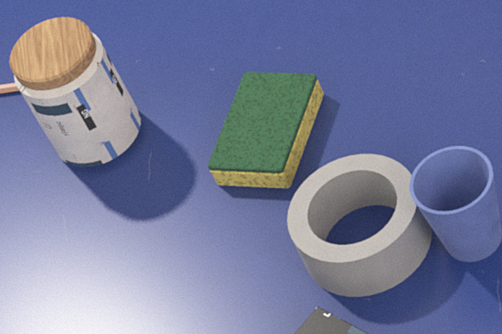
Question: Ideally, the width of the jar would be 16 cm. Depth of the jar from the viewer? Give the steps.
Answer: Real size ≈ 8.0 cm
Opposite edges: (33, 114), (115, 69)
Apparent size = sqrt((115 - 33)^2 + (114 - 69)^2) = 94 px
Focal length ≈ 2060 px
Distance = focal length * real size / apparent size = 2060 * 8.0 / 94 = 175.3 cm
